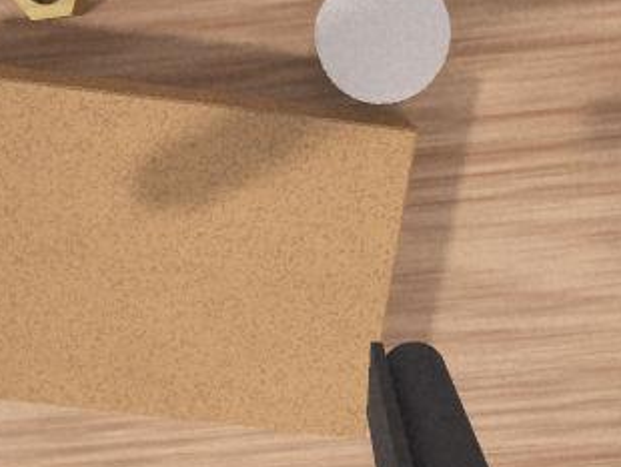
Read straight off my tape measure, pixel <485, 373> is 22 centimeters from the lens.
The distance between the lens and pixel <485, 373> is 22 centimeters.
